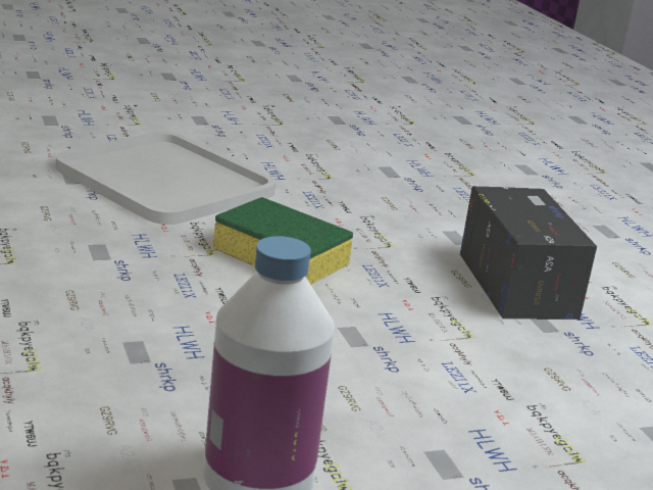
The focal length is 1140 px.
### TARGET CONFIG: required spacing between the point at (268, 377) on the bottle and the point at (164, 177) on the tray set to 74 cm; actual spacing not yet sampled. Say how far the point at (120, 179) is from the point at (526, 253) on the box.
40.9 cm.

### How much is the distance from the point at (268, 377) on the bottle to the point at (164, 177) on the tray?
51.7 cm.

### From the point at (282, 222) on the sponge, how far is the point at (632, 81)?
88 cm.

